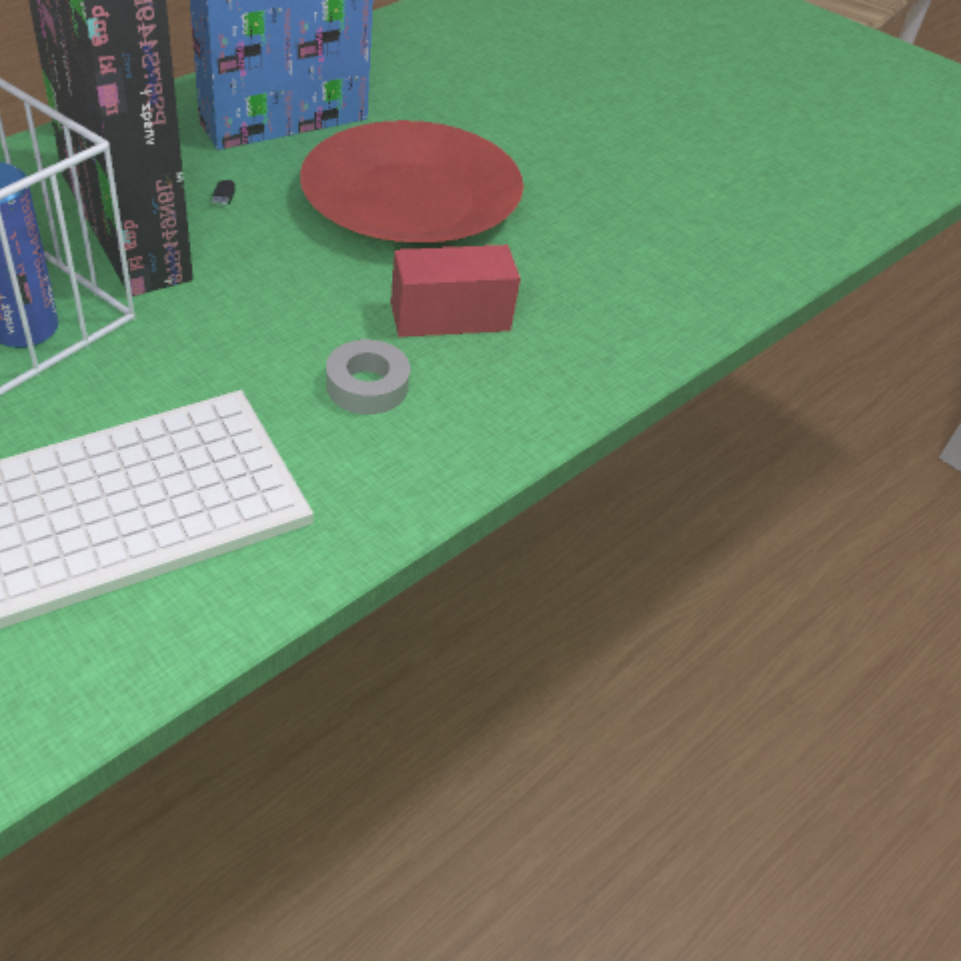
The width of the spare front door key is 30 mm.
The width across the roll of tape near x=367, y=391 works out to 60 mm.
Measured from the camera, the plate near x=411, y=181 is 982 mm away.
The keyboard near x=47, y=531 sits 676 mm from the camera.
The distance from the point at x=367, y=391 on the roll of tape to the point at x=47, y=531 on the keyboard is 246 mm.
